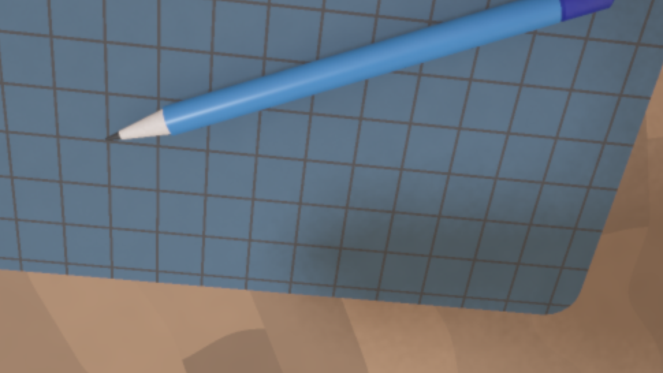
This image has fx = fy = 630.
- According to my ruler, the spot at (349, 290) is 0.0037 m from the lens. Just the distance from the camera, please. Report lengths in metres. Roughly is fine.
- I think there's been a mix-up: it looks like 0.17 m, not 0.0037 m.
